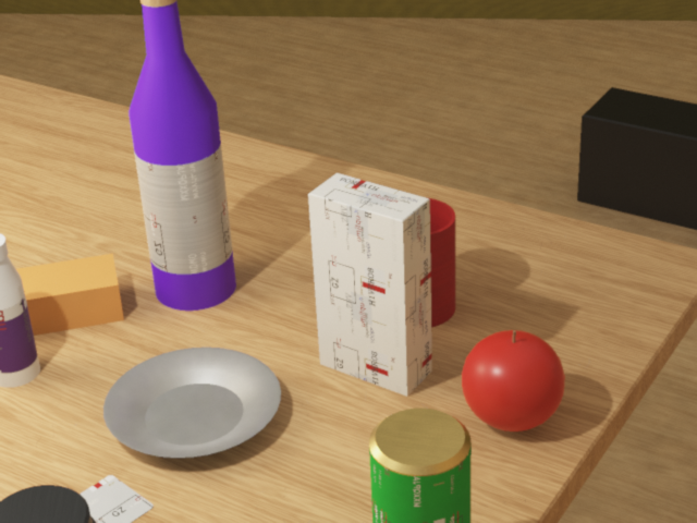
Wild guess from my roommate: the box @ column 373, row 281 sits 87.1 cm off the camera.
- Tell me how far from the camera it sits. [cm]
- Approx. 103.4 cm.
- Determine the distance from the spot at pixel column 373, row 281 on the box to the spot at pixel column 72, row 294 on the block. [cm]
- Approx. 29.4 cm.
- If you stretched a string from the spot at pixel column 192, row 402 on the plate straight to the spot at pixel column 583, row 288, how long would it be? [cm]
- Approx. 37.7 cm.
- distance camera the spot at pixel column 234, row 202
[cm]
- Approx. 136.6 cm.
